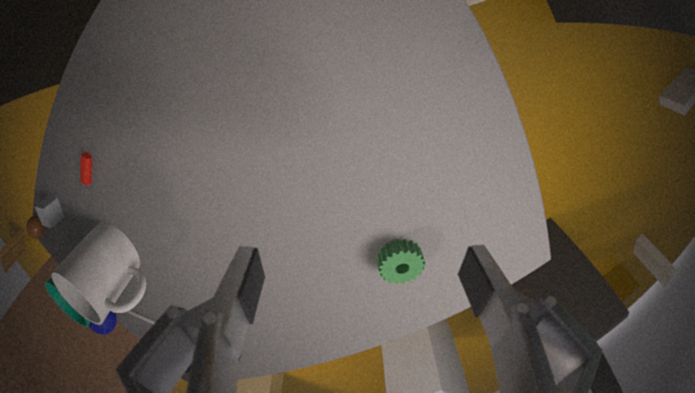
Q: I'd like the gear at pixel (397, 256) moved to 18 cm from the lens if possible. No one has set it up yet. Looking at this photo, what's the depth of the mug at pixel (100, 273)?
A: About 19 cm
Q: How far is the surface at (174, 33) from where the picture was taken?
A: About 14.7 cm
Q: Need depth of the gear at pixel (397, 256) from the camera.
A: About 22.9 cm
